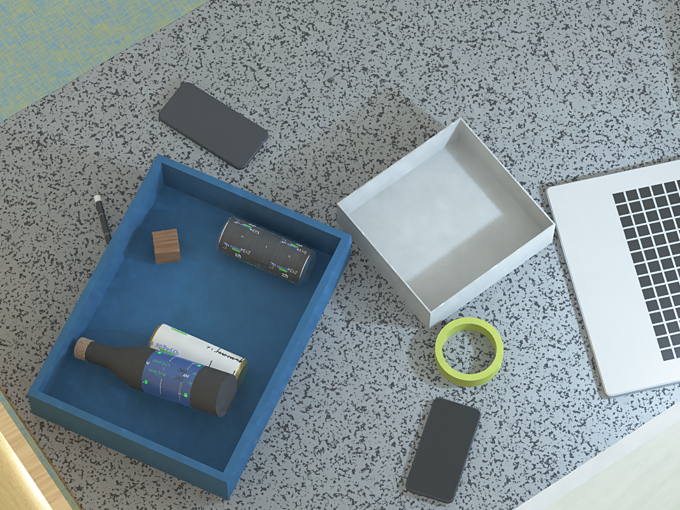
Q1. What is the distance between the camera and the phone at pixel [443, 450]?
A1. 3.7 metres

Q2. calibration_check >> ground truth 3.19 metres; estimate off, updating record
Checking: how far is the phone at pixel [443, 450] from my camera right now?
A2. 3.19 metres

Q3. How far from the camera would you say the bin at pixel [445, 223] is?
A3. 3.32 metres

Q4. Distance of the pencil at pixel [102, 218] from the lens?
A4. 3.31 metres

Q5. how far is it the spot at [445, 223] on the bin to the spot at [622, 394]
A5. 0.31 metres

